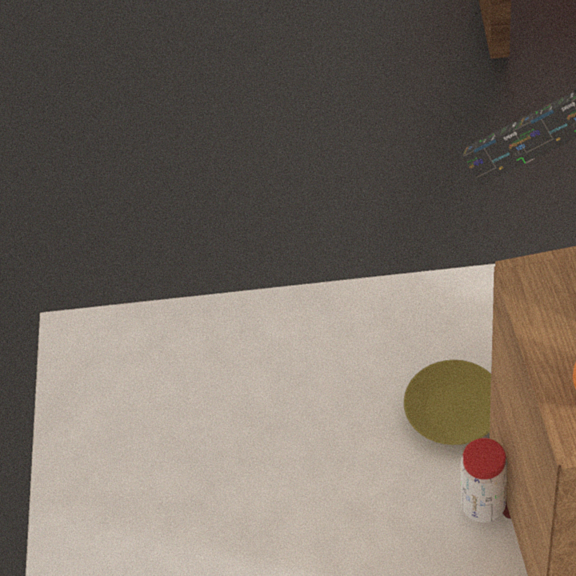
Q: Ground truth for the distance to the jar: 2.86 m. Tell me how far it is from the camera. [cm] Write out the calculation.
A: Distance from the camera: about 286.0 cm (as stated)
Answer: 286.0 cm
